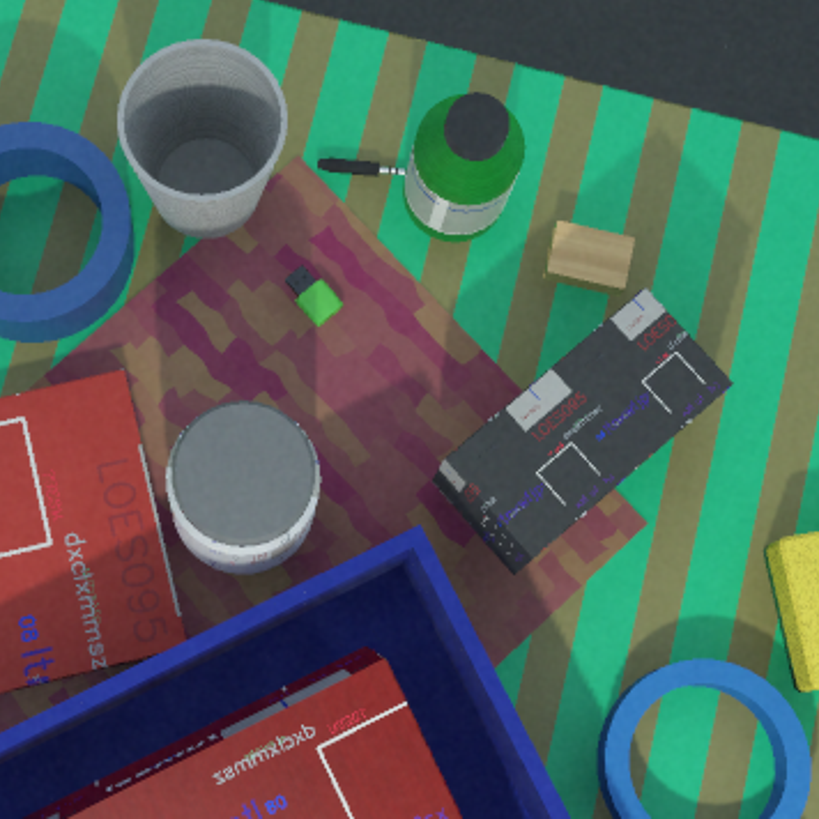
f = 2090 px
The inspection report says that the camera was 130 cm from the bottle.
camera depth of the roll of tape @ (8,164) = 139.3 cm
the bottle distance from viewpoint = 130 cm
